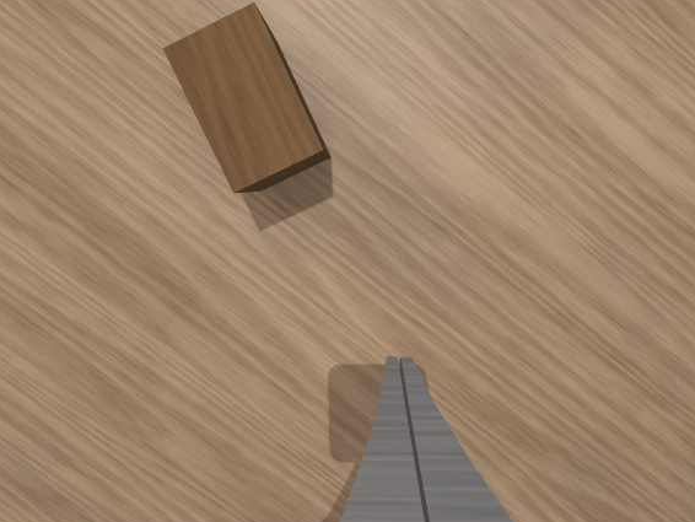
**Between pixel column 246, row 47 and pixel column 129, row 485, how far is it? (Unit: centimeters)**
23.7cm.

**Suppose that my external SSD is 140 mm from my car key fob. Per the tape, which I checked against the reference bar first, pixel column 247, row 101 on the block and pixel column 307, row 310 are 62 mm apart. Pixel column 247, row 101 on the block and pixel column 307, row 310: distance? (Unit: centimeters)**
6.2cm.

